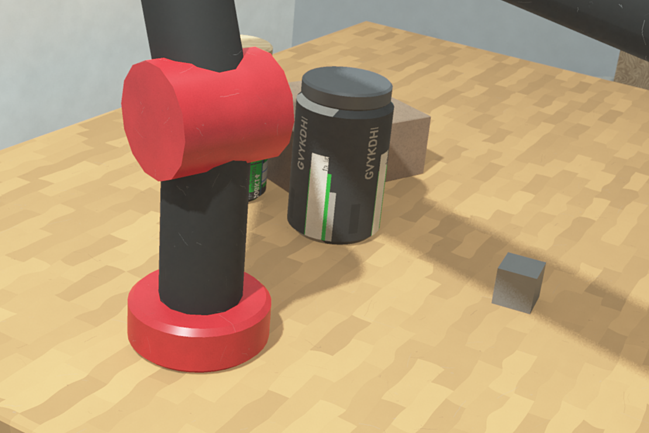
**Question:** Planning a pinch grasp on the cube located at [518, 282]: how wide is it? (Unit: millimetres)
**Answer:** 37mm

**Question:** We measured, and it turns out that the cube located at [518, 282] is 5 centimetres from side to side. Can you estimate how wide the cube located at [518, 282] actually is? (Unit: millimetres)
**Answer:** 50mm

